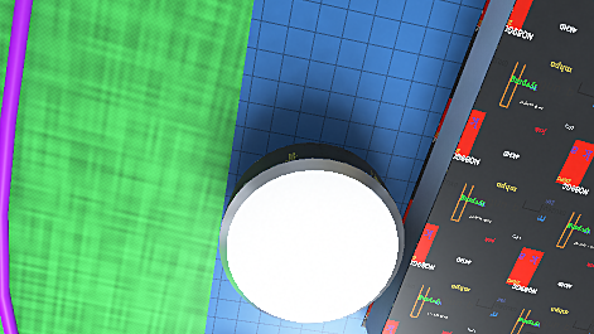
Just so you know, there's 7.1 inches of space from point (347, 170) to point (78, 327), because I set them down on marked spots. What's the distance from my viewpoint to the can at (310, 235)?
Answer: Roughly 7.5 inches.
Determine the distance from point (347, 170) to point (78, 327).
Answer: 7.1 inches.
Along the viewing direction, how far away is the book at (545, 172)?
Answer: Roughly 7.4 inches.
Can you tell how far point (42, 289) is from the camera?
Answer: Roughly 9.4 inches.
